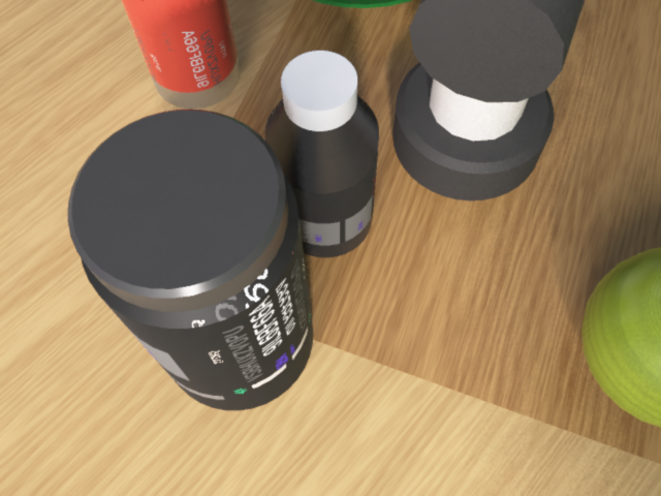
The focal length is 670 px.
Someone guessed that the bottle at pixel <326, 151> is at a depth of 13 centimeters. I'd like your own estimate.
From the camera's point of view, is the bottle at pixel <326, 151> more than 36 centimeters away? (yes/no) no
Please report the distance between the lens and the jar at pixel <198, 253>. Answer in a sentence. The jar at pixel <198, 253> has a depth from the camera of 20 centimeters.
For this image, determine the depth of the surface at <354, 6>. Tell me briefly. The camera depth at the surface at <354, 6> is 40 centimeters.
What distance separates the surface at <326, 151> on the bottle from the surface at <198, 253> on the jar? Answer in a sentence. As the crow flies, the surface at <326, 151> on the bottle to the surface at <198, 253> on the jar is 10 centimeters.
